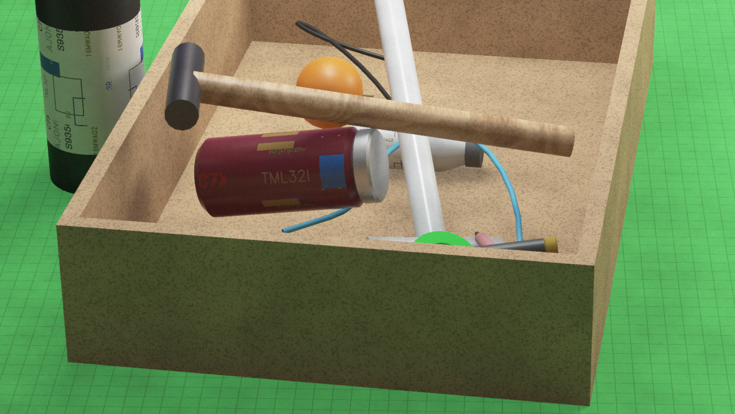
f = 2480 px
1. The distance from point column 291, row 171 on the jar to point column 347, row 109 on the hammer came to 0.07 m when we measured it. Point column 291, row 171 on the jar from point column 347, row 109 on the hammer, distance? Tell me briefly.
Straight line: 0.07 m.
